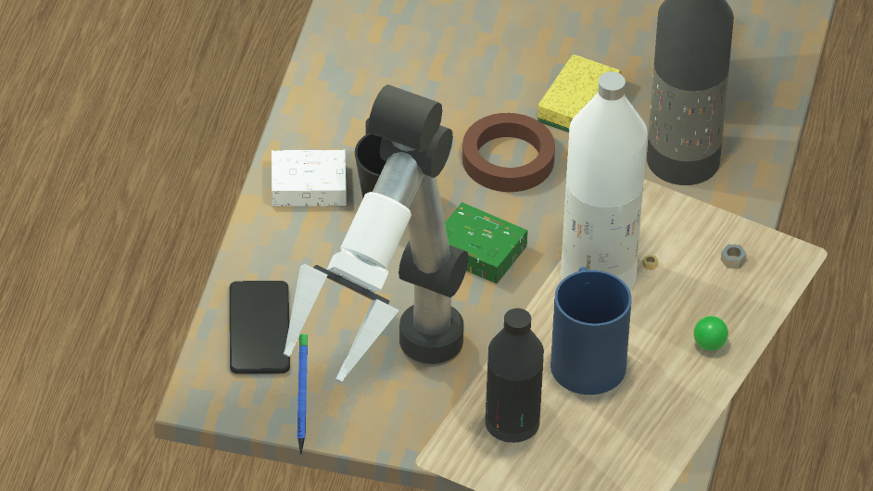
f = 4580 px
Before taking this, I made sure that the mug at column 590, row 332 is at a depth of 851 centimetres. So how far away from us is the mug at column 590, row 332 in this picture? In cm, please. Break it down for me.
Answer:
Depth ≈ 851.0 cm (given)
There's nothing to calculate: the depth is 851.0 cm.
